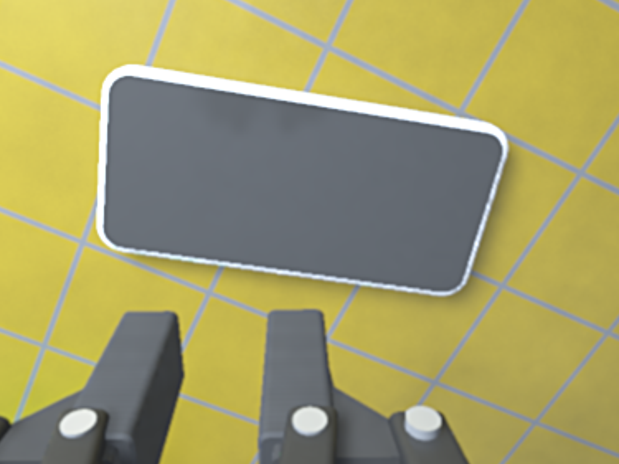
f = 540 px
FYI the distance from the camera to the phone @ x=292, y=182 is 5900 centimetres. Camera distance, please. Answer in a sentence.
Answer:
Roughly 19.8 centimetres. The 5900 centimetres figure must have the wrong number or unit.
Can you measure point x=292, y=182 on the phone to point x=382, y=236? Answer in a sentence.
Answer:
They're about 4.1 centimetres apart.
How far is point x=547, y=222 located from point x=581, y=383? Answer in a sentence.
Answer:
I get 8.5 centimetres.
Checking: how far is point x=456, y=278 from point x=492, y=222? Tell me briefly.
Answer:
roughly 2.7 centimetres
